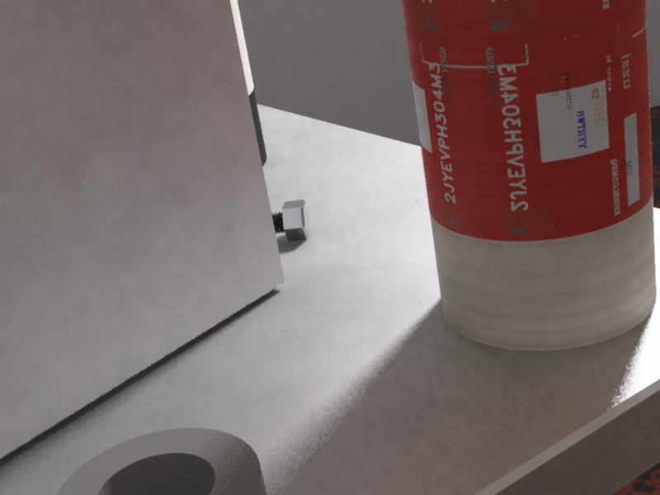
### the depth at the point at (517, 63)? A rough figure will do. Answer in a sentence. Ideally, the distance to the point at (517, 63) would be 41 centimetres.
The camera is separated from the point at (517, 63) by 31 centimetres.

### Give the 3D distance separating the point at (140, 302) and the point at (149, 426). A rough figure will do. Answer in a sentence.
From the point at (140, 302) to the point at (149, 426) it is 5 centimetres.

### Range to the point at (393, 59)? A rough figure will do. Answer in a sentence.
The distance from the camera to the point at (393, 59) is 307 centimetres.

